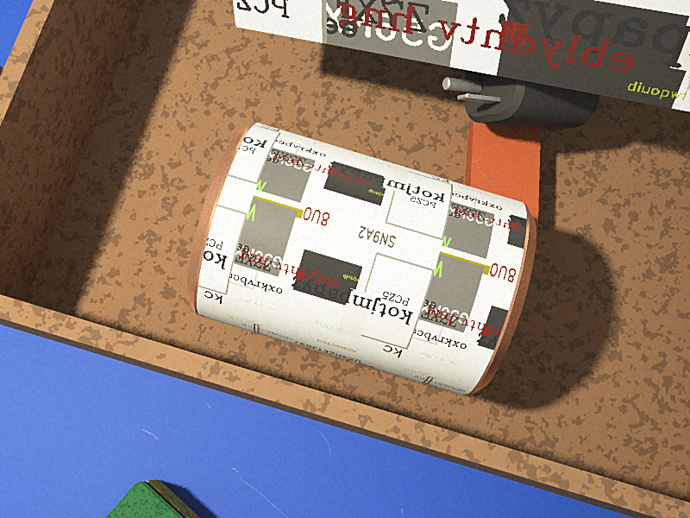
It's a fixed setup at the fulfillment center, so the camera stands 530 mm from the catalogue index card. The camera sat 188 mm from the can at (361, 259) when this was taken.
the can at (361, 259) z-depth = 188 mm
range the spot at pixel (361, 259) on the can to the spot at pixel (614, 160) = 115 mm
